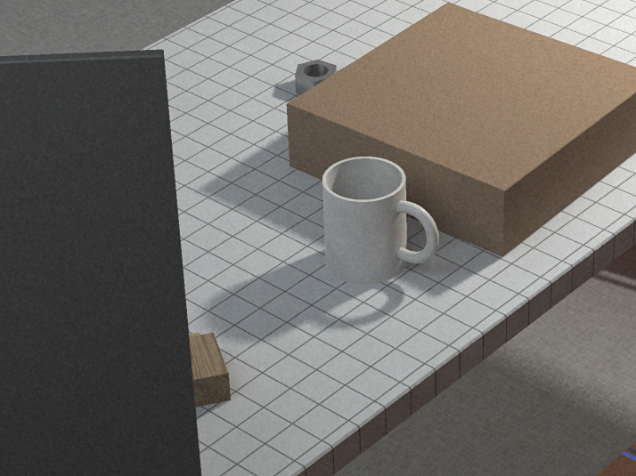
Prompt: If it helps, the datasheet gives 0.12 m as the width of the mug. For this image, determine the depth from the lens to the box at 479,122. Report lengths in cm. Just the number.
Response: 231

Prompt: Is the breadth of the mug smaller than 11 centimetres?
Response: no

